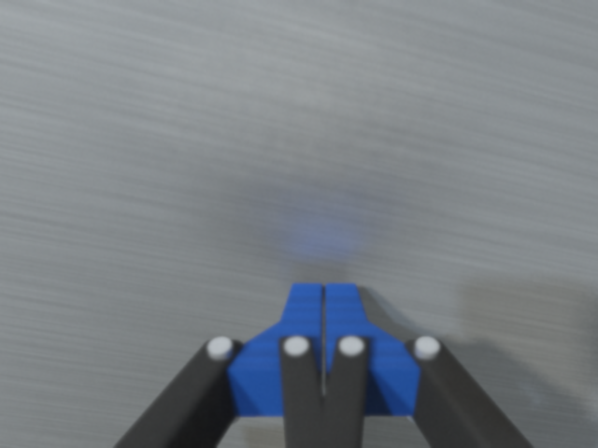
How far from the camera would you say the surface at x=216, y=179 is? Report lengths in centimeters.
10.6 cm.
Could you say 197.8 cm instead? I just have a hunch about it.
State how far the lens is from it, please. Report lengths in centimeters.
10.6 cm.
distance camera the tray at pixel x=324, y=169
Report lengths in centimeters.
10.4 cm.
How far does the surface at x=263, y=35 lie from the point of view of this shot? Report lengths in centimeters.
9 cm.
